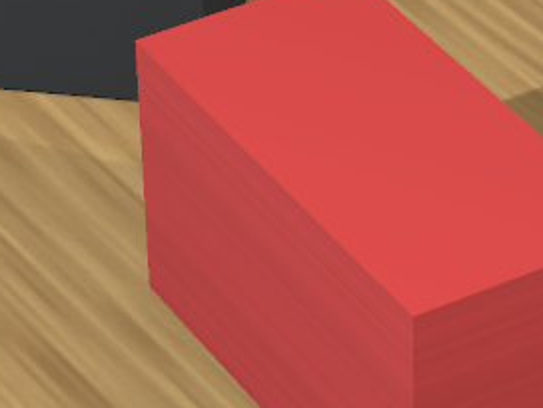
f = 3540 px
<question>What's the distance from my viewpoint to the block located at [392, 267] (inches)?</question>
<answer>15.1 in.</answer>
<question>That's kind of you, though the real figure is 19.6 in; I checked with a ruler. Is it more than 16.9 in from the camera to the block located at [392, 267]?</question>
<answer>Yes.</answer>
